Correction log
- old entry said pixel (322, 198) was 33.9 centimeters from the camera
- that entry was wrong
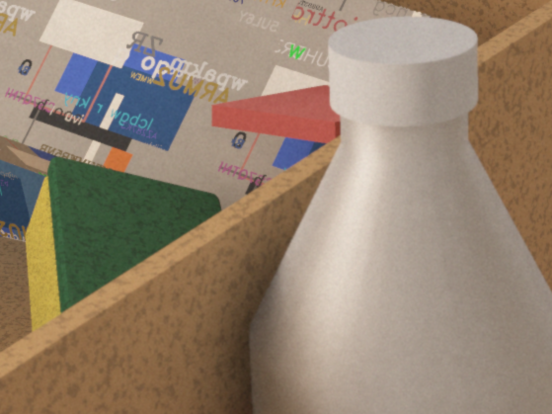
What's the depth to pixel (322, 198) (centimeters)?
45.8
